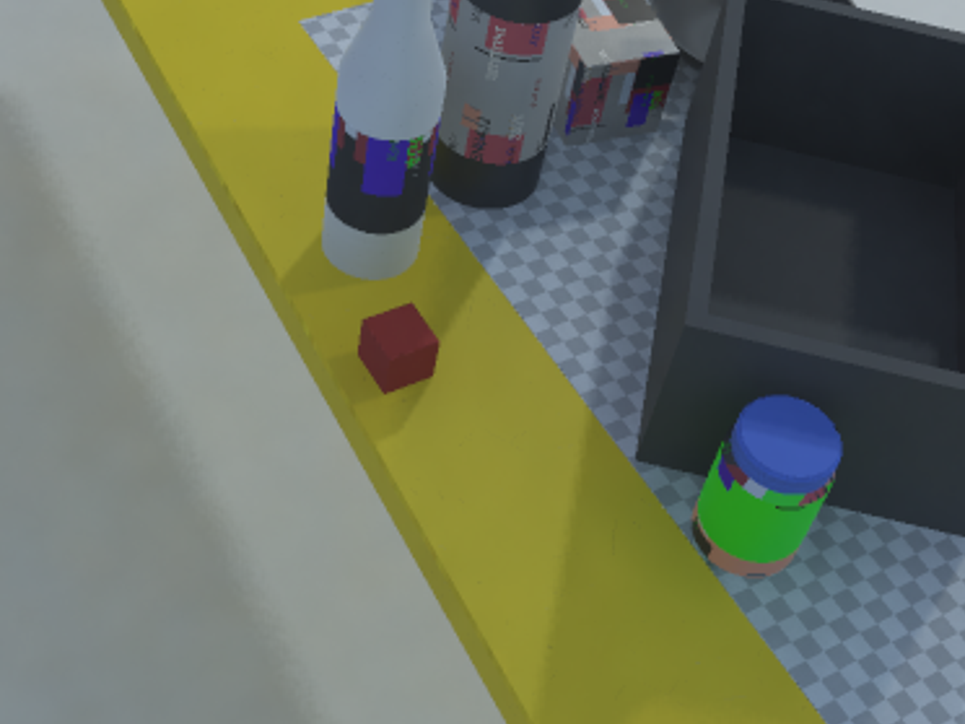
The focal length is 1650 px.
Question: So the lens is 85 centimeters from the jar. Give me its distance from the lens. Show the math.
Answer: Distance = 85.0 cm (as stated)
No estimate is needed, so the answer is 85.0 cm.
